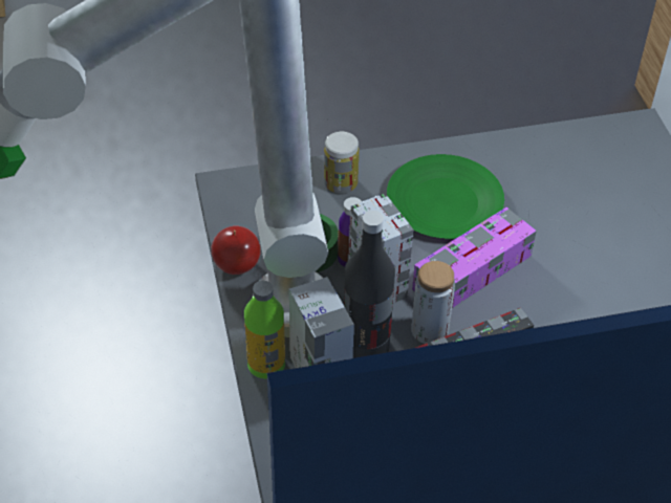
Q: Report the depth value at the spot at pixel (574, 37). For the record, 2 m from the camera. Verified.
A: 2 m.
